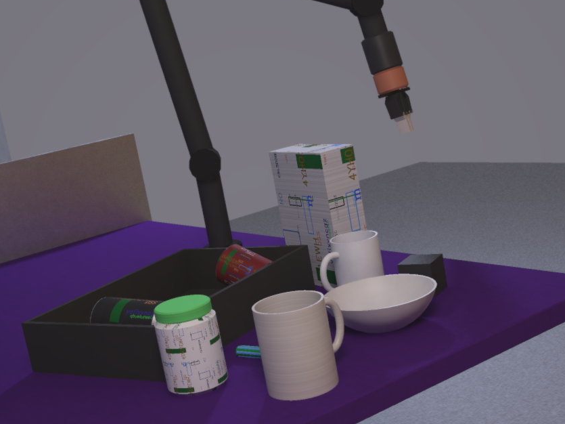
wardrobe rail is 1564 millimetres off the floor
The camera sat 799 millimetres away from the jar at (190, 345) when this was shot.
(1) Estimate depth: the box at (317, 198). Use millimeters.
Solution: 1044 millimetres
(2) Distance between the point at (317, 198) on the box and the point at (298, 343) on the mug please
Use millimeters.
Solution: 318 millimetres
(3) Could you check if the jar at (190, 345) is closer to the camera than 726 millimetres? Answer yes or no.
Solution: No
